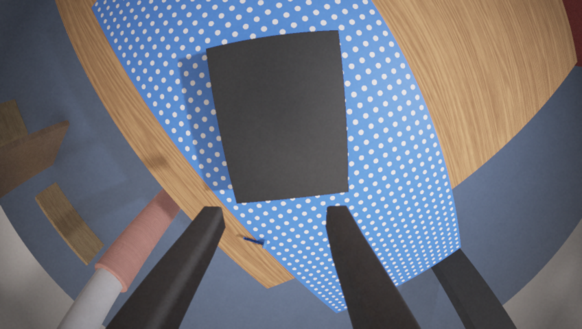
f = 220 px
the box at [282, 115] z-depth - 183 mm
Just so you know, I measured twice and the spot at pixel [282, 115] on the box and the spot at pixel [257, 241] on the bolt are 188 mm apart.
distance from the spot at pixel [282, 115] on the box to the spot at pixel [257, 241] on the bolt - 188 mm
